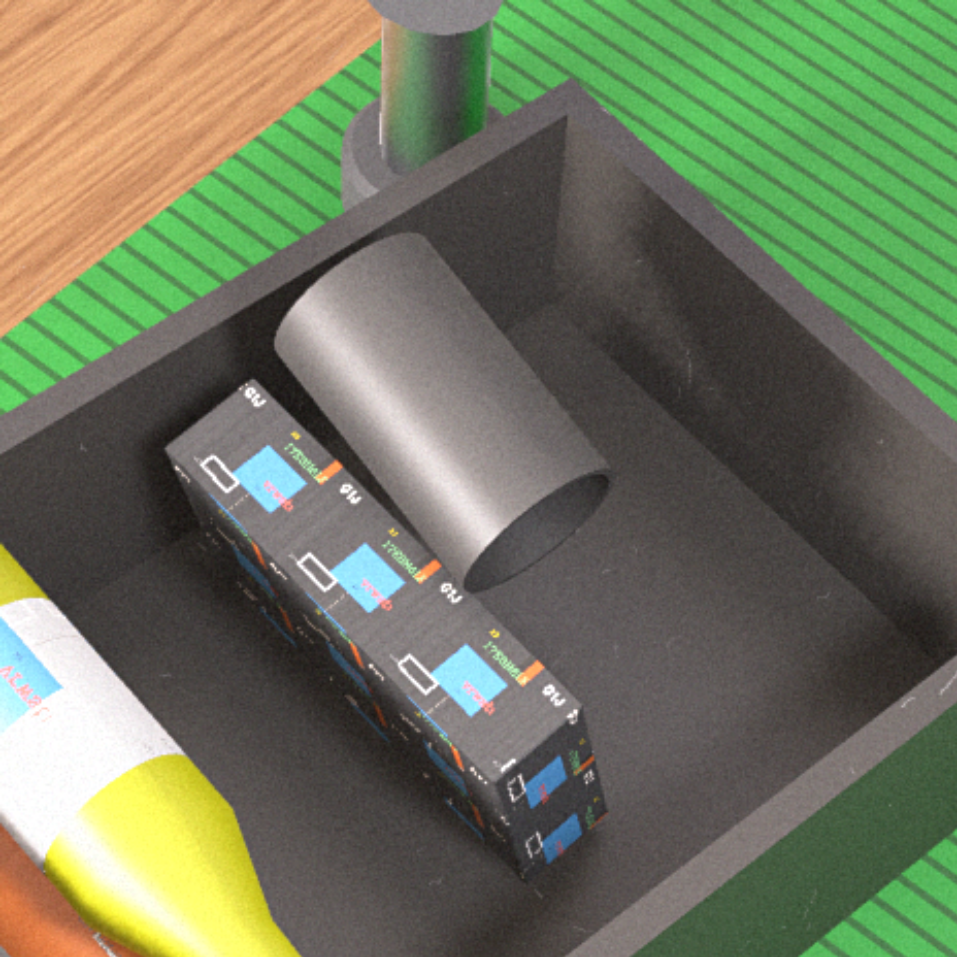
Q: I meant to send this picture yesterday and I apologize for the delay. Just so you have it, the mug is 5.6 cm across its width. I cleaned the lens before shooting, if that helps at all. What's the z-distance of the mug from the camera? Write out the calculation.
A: Actual size = 5.6 cm (as stated)
Edges: (369, 468), (516, 351)
Size in the image = √((516 - 369)² + (468 - 351)²) = 188 px
Focal length ≈ 3220 px
Distance from the camera = focal length · actual size / size in the image = 3220 · 5.6 / 188 = 95.9 cm
